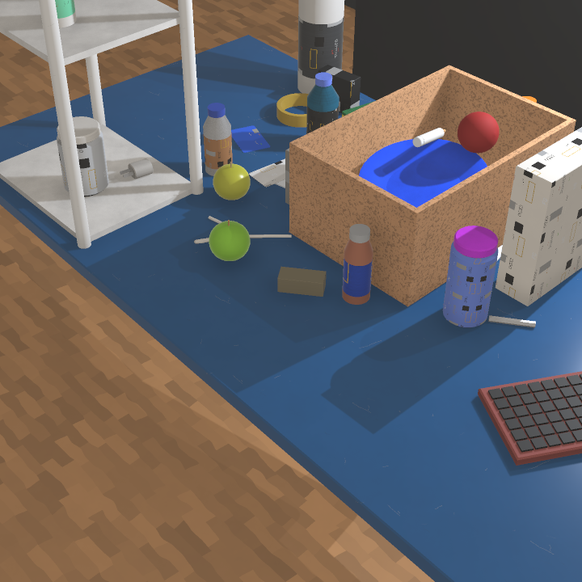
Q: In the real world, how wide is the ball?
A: 0.06 m or so.
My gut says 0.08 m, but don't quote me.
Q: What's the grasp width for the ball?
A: Close to 0.06 m.
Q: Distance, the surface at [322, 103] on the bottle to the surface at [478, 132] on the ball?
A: I get 0.32 m.
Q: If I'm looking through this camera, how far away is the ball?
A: About 1.61 m.
